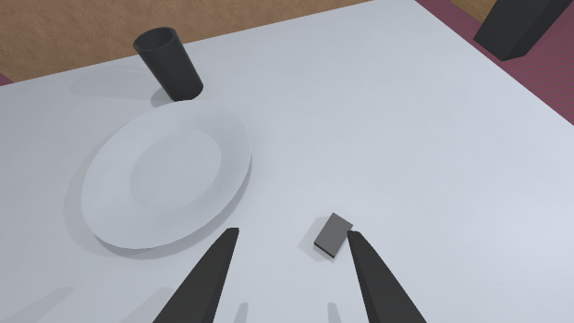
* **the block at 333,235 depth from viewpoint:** 25.5 centimeters.
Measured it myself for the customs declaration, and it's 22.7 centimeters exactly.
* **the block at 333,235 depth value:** 22.7 centimeters.
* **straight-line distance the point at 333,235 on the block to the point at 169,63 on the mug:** 32.6 centimeters.
